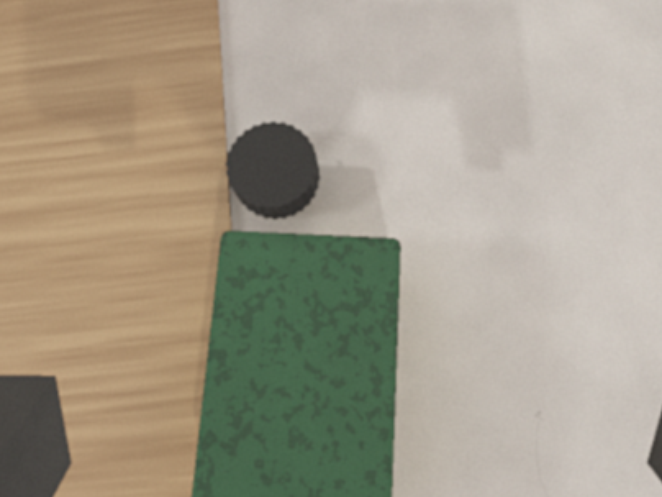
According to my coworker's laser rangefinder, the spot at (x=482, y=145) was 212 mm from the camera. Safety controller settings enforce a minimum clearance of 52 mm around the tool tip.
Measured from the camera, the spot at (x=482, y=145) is 212 mm away.
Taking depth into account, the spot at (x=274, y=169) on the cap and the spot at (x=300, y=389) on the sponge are 77 mm apart.
